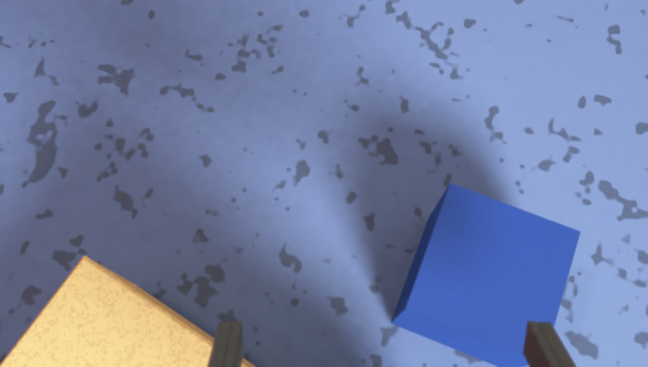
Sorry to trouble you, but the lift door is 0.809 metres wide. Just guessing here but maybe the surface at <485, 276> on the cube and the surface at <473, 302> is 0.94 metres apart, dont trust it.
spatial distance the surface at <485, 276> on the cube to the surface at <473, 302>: 0.008 metres
